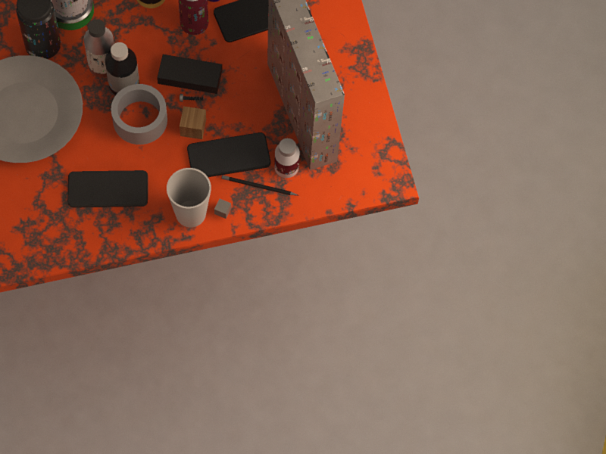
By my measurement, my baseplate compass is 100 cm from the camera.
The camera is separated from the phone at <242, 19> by 323 cm.
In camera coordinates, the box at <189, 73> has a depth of 317 cm.
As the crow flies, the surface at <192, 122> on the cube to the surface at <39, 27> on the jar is 32 cm.
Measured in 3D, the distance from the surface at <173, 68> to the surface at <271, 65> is 18 cm.
